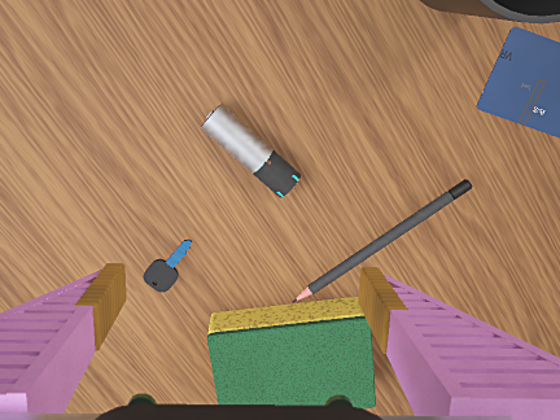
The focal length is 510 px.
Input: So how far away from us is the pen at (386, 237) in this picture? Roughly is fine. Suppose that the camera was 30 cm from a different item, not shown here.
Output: 35 cm
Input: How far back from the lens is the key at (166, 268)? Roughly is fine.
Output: 36 cm
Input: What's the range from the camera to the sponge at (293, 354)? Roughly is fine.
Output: 35 cm
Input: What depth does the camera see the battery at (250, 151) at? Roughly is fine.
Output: 32 cm
